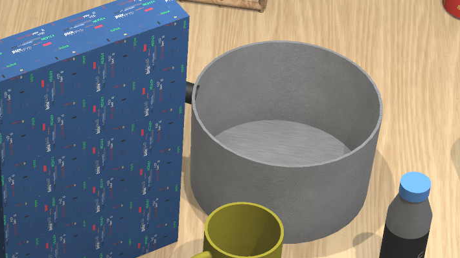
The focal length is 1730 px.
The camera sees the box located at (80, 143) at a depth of 165 cm.
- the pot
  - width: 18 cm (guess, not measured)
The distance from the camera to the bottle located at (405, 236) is 172 cm.
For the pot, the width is 19 cm.
